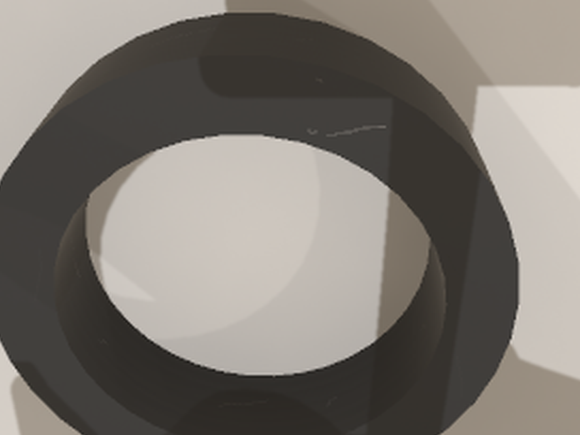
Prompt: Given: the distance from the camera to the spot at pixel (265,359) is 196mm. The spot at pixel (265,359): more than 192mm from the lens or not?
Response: yep

